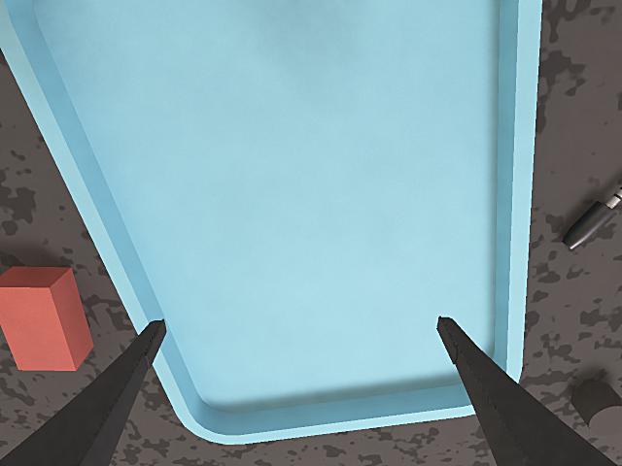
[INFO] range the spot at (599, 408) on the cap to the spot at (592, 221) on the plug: 11.1 cm
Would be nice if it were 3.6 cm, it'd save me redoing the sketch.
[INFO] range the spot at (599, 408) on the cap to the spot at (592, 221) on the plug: 11.1 cm
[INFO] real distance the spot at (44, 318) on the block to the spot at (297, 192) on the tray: 13.3 cm
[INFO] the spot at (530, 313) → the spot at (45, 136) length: 23.4 cm
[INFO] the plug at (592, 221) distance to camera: 17.2 cm
